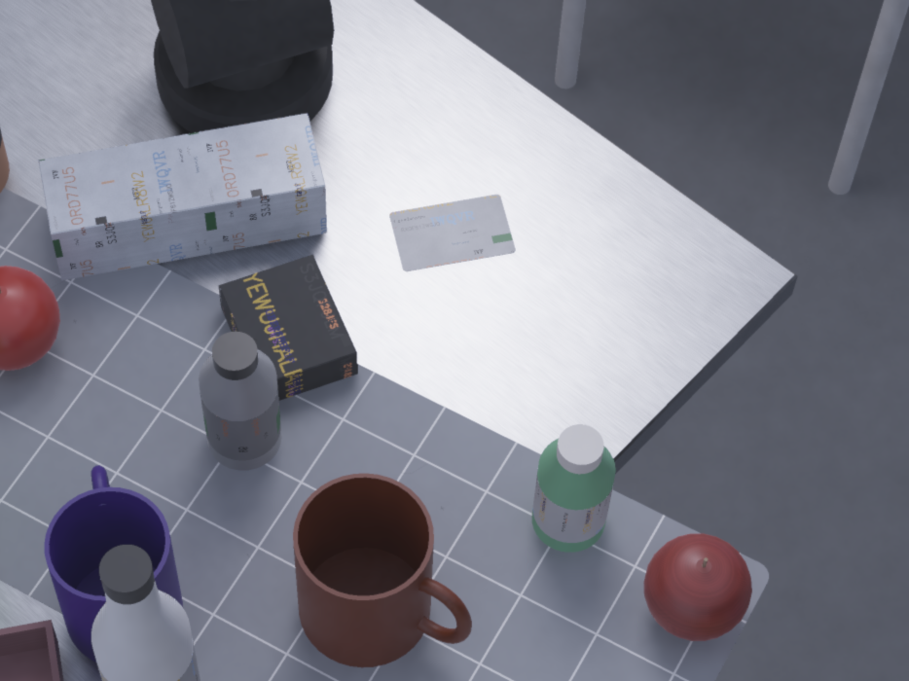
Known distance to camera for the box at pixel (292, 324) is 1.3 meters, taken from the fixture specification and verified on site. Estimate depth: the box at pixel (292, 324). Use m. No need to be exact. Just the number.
1.3
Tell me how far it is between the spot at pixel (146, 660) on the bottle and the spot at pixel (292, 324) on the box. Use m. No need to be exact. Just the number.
0.3
